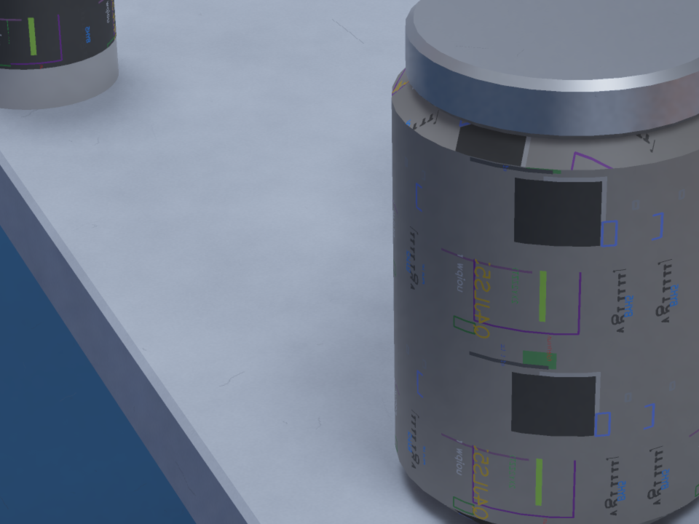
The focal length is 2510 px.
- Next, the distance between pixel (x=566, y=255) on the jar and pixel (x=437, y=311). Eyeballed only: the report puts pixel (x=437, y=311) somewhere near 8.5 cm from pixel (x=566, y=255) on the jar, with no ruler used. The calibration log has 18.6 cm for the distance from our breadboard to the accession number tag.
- Estimated: 4 cm.
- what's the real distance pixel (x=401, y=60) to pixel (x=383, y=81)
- 1.9 cm
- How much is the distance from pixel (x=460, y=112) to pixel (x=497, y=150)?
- The distance is about 1.3 cm.
